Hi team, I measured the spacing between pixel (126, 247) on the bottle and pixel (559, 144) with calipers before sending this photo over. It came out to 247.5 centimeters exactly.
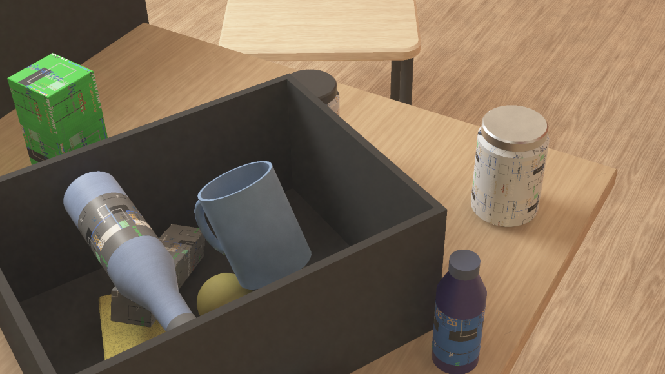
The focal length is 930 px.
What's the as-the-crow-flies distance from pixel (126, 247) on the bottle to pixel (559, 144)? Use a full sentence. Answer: The vector from pixel (126, 247) on the bottle to pixel (559, 144) has a length of 247.5 centimeters.
